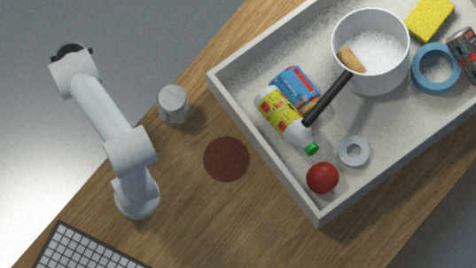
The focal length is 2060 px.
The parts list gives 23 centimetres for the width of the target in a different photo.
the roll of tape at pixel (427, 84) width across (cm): 11
